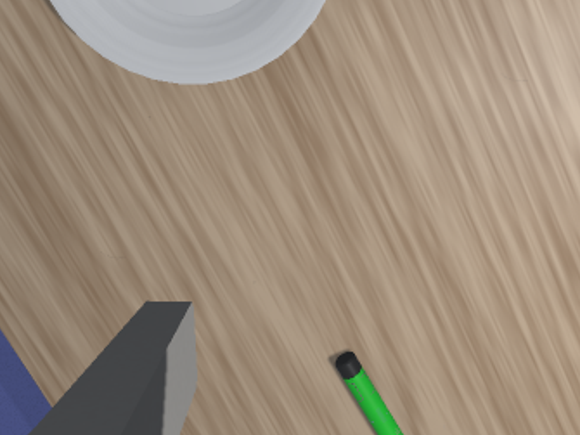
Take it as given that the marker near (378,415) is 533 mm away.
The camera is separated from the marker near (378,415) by 533 mm.
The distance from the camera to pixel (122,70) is 474 mm.
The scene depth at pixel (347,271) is 512 mm.
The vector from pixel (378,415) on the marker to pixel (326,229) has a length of 148 mm.
